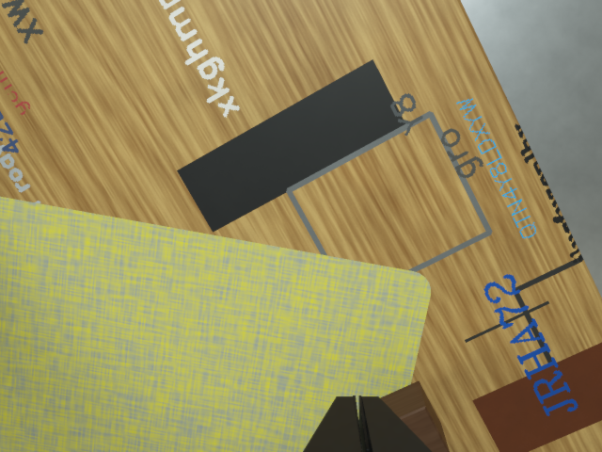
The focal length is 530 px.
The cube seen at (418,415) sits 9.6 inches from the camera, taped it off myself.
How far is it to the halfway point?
4.8 inches

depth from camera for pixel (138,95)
10 inches

